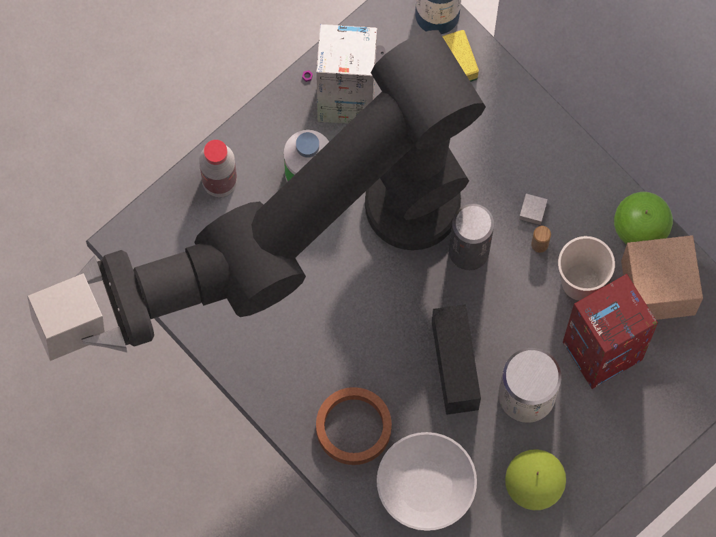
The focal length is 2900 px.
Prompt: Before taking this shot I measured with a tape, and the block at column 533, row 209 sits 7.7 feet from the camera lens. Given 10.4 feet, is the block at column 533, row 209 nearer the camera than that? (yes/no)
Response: yes

